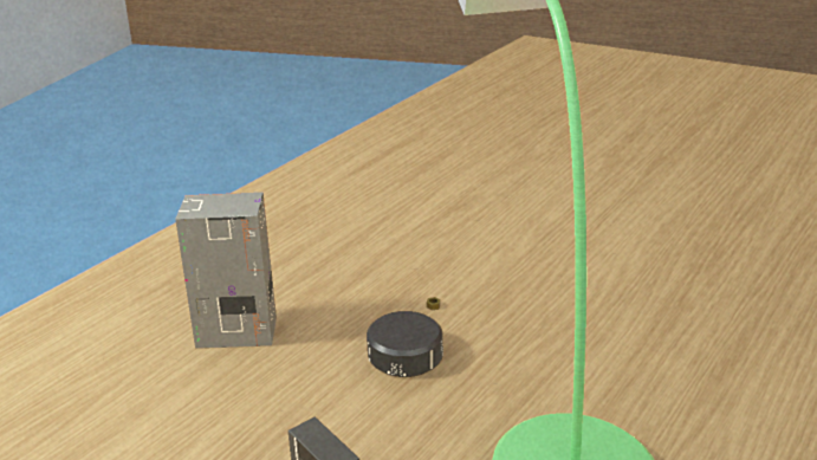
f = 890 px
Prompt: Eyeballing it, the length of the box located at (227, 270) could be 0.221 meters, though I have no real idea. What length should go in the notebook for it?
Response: 0.182 meters

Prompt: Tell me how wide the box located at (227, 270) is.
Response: 0.097 meters

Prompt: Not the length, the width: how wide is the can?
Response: 0.083 meters

